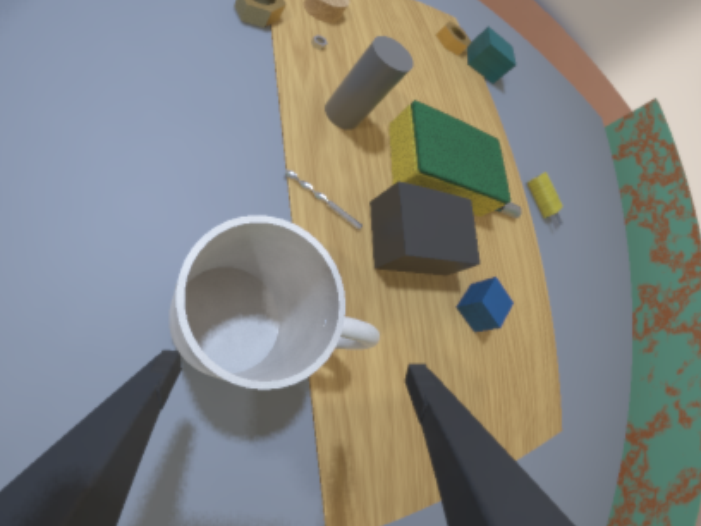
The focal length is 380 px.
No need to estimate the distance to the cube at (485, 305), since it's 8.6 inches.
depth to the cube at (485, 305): 8.6 inches
